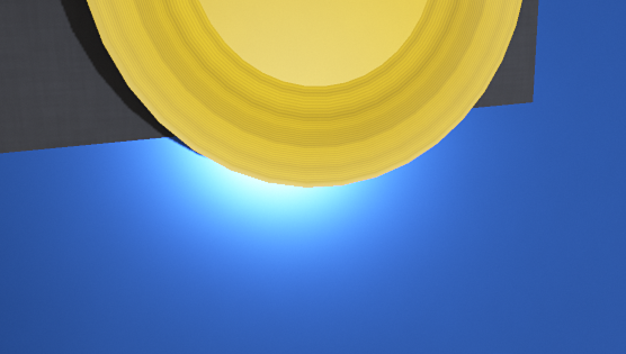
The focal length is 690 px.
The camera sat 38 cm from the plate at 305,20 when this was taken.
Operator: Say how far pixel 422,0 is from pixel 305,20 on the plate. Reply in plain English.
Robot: Straight line: 7.7 cm.
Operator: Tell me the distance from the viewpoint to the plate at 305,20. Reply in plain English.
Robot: The depth is 38 cm.
